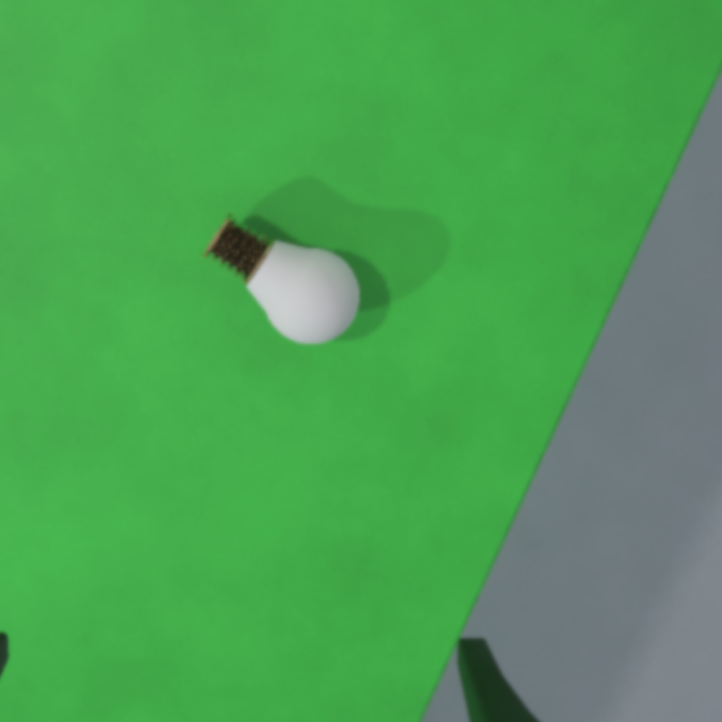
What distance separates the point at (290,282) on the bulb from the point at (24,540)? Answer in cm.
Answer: Looks like 13.9 cm.
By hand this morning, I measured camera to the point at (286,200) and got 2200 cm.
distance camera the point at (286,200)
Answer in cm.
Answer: I think there's been a mix-up: it looks like 31.7 cm, not 2200 cm.
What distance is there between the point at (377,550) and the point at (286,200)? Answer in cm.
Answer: I'd say 12.7 cm.
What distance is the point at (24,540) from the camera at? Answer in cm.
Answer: The point at (24,540) sits about 34.7 cm away.
